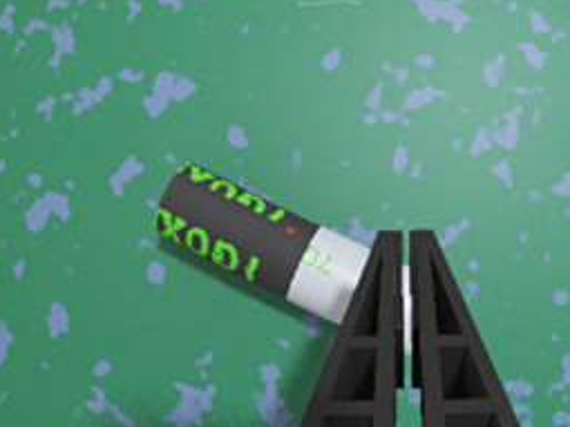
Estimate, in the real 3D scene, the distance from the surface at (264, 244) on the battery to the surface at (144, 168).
approximately 1.7 inches
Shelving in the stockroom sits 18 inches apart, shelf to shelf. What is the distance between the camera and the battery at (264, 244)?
approximately 4.9 inches
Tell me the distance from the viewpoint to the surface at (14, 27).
approximately 6.2 inches
